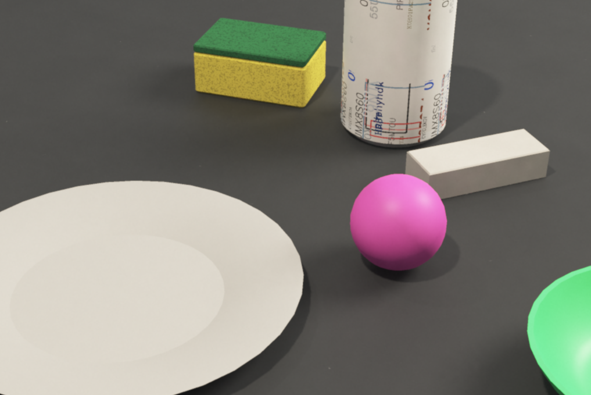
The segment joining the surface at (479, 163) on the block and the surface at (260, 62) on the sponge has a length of 19.7 centimetres.
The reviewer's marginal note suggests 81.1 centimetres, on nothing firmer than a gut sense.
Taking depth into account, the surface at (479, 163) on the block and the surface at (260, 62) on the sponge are 19.7 centimetres apart.
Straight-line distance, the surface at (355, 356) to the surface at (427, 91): 24 centimetres.
